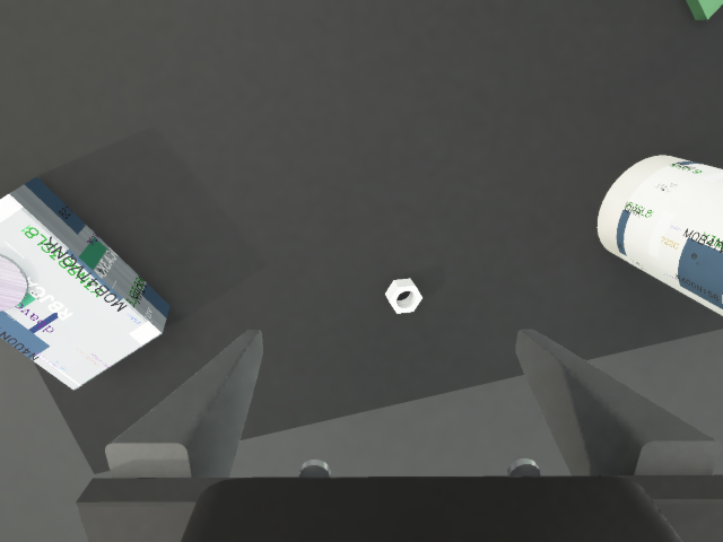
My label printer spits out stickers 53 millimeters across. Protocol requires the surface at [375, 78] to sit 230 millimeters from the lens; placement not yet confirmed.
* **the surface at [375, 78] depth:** 188 millimeters.
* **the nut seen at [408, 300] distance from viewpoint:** 240 millimeters.
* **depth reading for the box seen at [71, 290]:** 174 millimeters.
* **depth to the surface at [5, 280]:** 164 millimeters.
